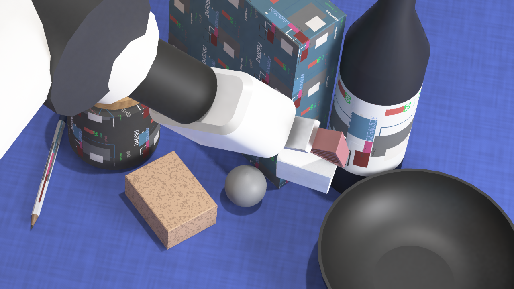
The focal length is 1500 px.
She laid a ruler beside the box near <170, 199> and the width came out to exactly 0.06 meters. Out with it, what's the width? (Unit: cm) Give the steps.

Real span ≈ 6.0 cm (your figure)
No estimate is needed, so the answer is 6.0 cm.
